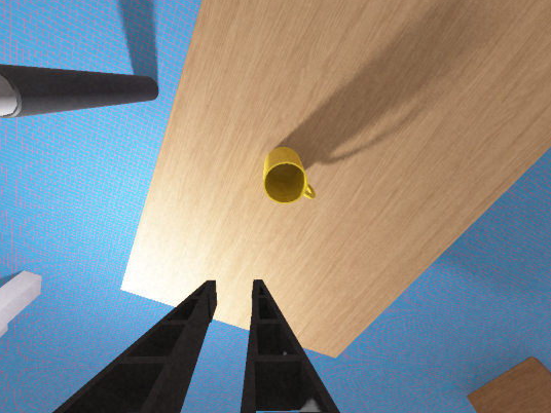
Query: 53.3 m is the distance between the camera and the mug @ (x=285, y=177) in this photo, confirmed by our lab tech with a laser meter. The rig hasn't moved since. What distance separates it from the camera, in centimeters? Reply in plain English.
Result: I think there's been a mix-up: it looks like 53.3cm, not 53.3 m.
